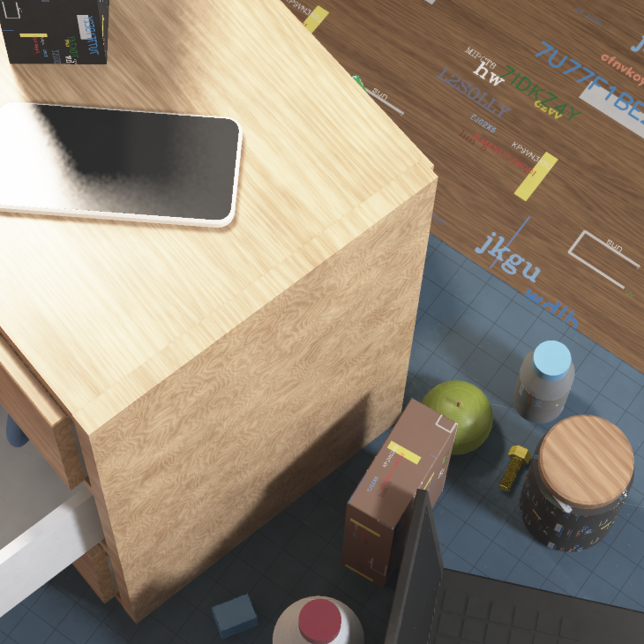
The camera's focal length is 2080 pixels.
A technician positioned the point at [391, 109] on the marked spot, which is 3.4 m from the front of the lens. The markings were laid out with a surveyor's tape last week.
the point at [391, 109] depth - 3.4 m.
